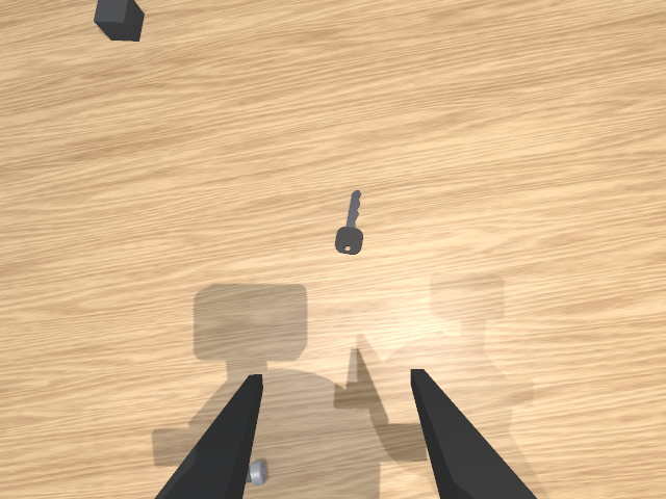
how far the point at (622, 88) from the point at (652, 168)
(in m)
0.065 meters
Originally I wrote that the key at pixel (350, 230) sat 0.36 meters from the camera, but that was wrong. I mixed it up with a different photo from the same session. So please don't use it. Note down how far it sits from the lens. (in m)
0.359 meters
